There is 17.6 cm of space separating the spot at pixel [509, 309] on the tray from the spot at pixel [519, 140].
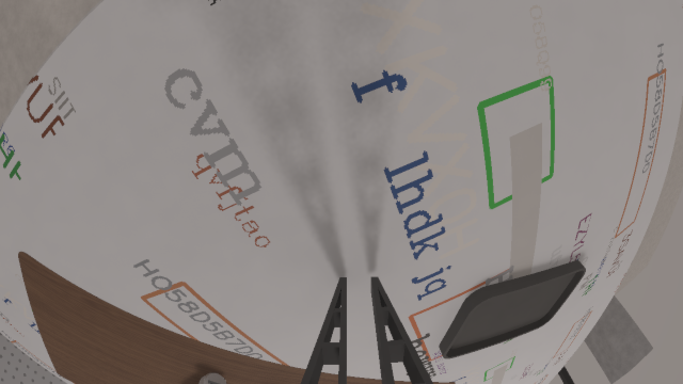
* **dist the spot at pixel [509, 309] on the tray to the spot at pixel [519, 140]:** 17.6 cm
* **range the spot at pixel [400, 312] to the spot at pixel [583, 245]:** 18.7 cm
